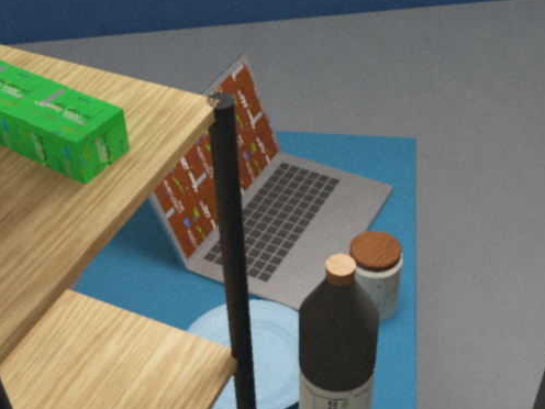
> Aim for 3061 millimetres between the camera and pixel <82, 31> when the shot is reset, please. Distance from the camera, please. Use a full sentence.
The camera is separated from pixel <82, 31> by 3531 millimetres.
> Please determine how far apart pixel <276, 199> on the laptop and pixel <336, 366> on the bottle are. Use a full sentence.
The Euclidean distance from pixel <276, 199> on the laptop to pixel <336, 366> on the bottle measures 528 millimetres.
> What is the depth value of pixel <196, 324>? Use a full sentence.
Pixel <196, 324> has a depth from the camera of 1152 millimetres.
